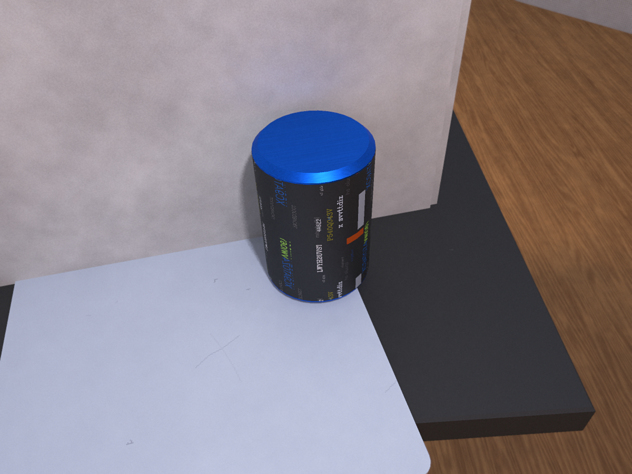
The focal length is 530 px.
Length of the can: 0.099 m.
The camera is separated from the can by 0.236 m.
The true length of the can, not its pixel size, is 0.099 m.
